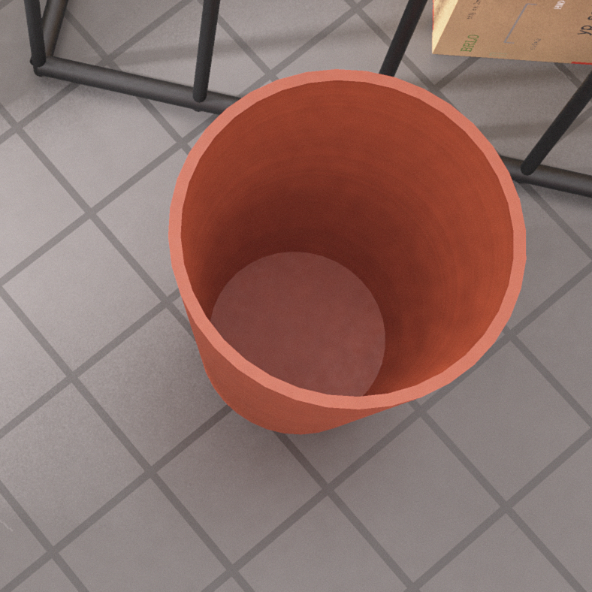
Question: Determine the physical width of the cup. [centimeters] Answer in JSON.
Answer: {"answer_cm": 8.6}

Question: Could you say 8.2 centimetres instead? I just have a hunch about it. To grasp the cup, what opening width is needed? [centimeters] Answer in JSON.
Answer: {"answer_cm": 8.6}

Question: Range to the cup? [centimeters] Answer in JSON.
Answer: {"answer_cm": 43.3}

